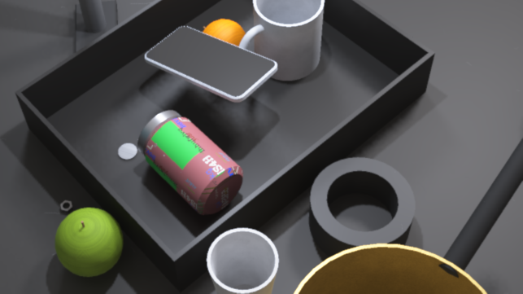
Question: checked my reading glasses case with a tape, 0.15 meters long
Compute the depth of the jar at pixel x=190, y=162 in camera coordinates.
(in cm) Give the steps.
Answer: True span ≈ 13.0 cm
Opposite edges: (149, 121), (230, 201)
Span in pixels = √((230 − 149)² + (201 − 121)²) = 114 px
Focal length ≈ 840 px
Depth = focal length × true span ÷ span in pixels = 840 × 13.0 ÷ 114 = 95.8 cm
